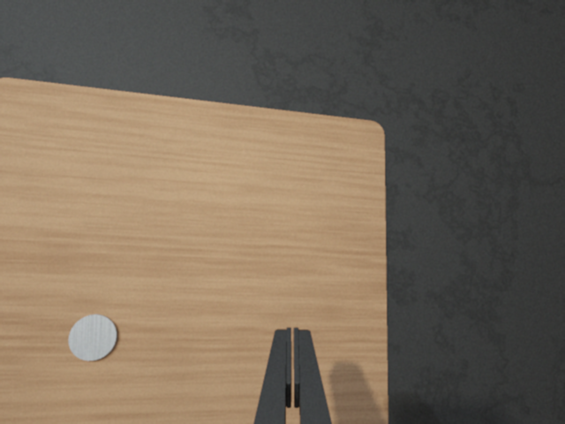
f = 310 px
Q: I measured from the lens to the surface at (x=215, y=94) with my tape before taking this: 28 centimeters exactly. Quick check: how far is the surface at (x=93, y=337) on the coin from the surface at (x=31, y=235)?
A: 9.1 centimeters.
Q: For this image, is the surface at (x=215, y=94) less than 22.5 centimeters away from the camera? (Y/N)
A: N.
